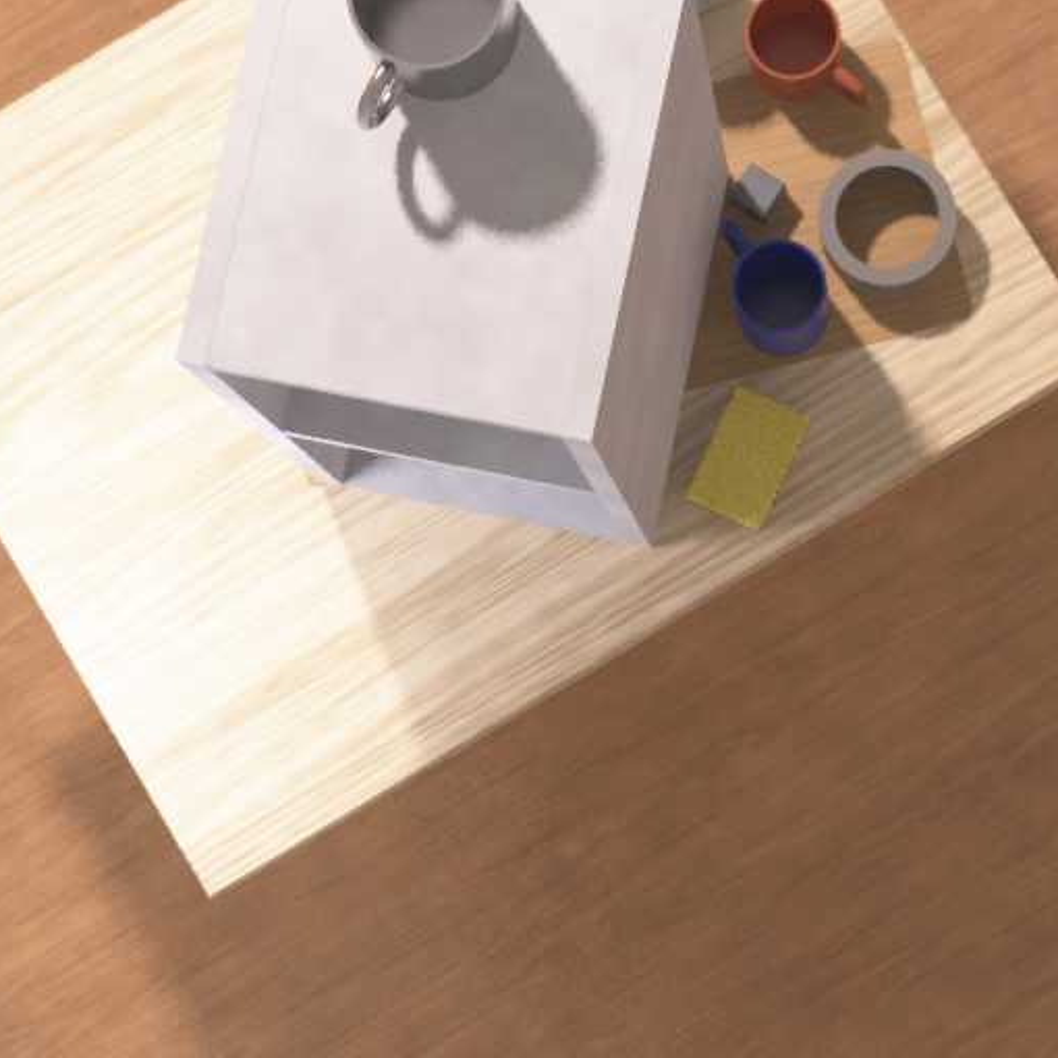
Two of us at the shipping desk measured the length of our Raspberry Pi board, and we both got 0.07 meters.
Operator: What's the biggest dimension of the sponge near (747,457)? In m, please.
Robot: 0.09
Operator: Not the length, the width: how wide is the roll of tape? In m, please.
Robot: 0.1
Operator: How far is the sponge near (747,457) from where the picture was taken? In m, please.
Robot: 2.87
